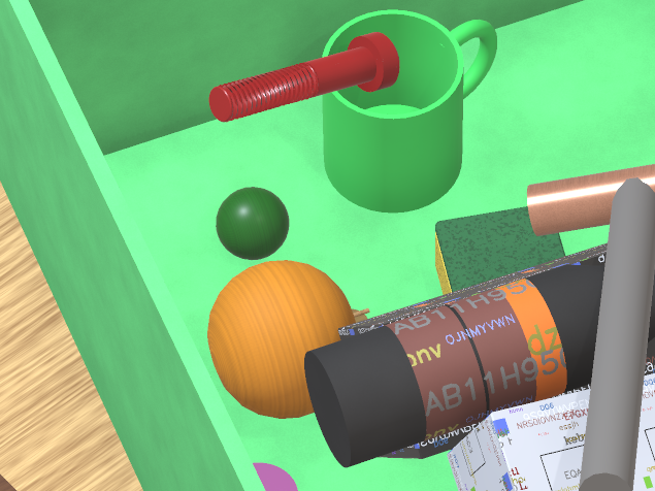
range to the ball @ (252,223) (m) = 2.3
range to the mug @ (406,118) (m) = 2.3
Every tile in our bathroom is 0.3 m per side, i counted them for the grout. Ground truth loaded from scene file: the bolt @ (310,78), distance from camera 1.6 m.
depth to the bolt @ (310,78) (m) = 1.6
